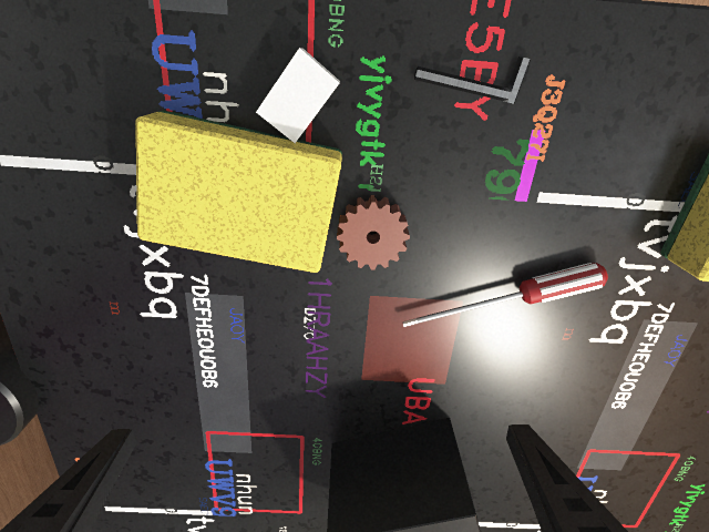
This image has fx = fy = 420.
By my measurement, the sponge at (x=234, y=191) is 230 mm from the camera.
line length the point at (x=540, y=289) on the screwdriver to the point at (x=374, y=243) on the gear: 114 mm.
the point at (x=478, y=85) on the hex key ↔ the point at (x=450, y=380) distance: 214 mm.
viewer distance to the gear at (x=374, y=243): 262 mm.
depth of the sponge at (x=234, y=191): 230 mm.
